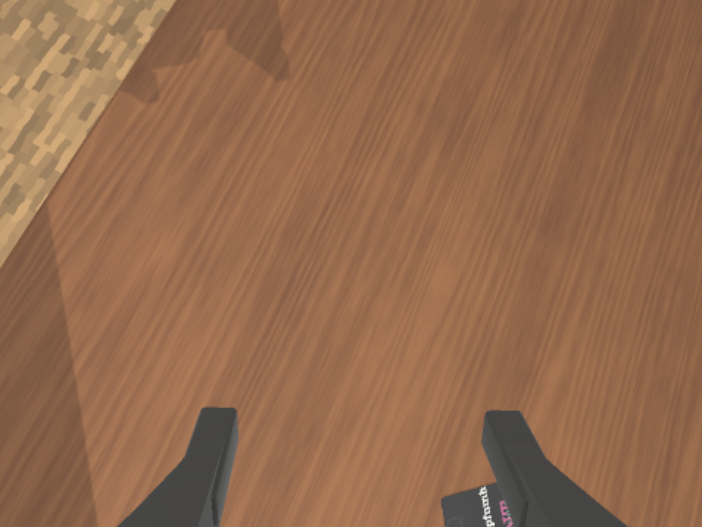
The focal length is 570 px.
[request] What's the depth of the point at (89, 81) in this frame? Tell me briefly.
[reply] About 113.7 centimetres from the camera.
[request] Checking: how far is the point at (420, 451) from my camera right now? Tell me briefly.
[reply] Somewhere near 34.5 centimetres.
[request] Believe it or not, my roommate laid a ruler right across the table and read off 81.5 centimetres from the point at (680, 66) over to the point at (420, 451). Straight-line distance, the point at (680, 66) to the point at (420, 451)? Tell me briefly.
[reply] It comes to 81.5 centimetres.
